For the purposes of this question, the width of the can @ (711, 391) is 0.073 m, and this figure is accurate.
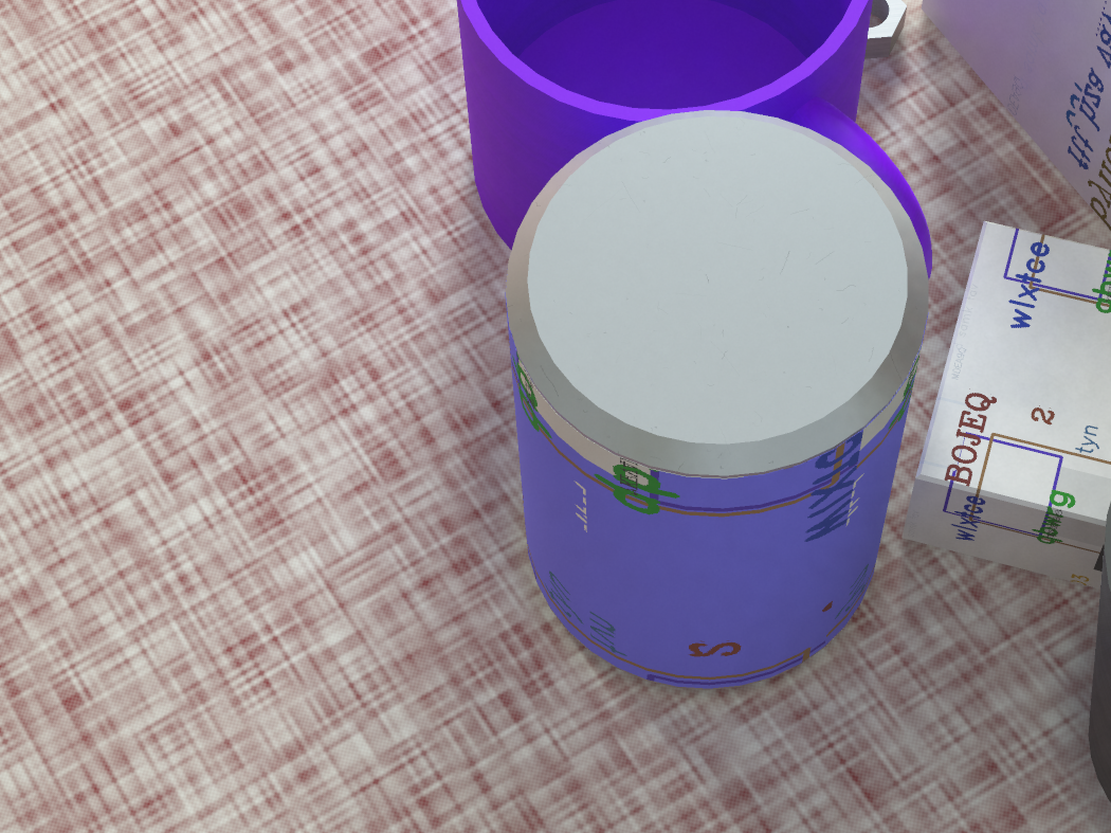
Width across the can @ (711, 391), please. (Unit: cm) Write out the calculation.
True span ≈ 7.3 cm (your figure)
There's nothing to calculate: the width is 7.3 cm.
